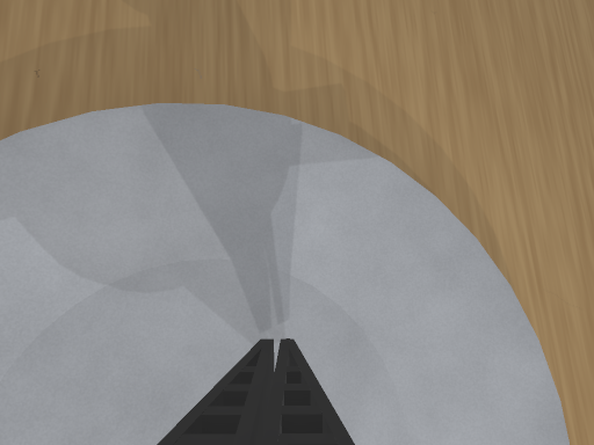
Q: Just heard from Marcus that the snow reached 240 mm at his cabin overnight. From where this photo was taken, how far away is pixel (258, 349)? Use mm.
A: ~112 mm
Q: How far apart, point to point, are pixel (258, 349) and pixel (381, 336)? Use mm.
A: ~49 mm
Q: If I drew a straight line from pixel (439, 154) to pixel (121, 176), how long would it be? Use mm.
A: ~130 mm
